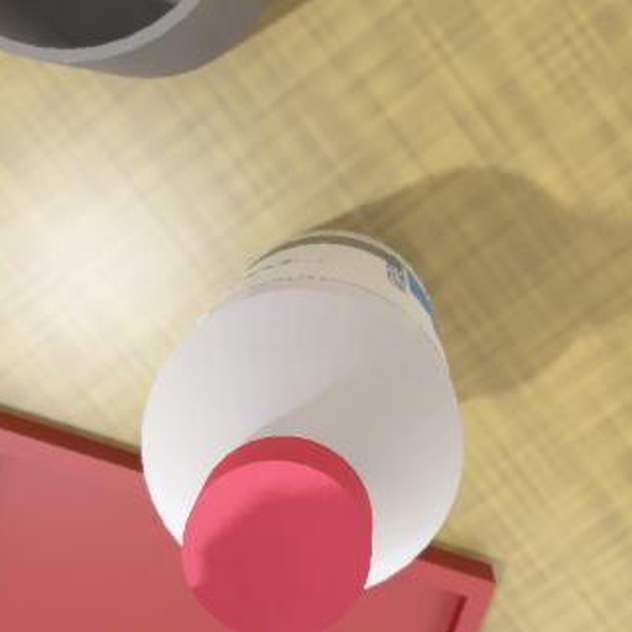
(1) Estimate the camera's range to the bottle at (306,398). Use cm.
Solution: 18.5
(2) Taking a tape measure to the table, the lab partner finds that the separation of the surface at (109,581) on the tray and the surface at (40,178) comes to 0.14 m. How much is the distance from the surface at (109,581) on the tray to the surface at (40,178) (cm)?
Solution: 14
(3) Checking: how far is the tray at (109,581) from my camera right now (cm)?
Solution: 36.3
